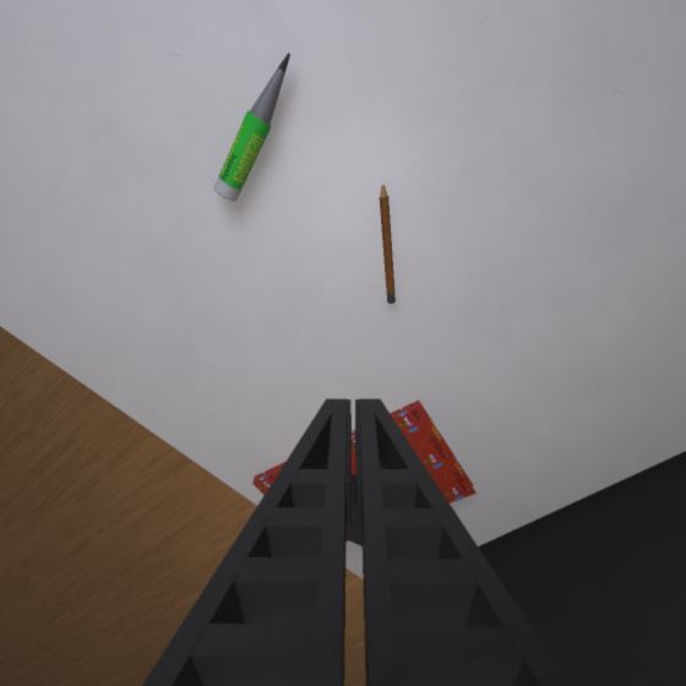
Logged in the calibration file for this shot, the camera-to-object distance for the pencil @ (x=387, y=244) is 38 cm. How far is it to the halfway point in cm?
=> 19
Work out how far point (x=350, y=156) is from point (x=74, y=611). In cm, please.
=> 300
